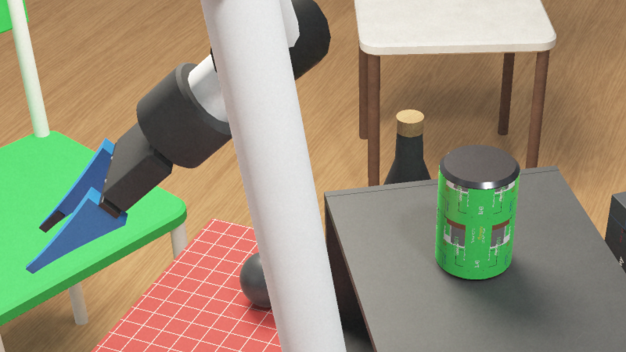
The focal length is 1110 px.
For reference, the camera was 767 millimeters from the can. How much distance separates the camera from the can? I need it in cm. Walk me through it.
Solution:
Depth = 76.7 cm (your figure)
There's nothing to calculate: the depth is 76.7 cm.
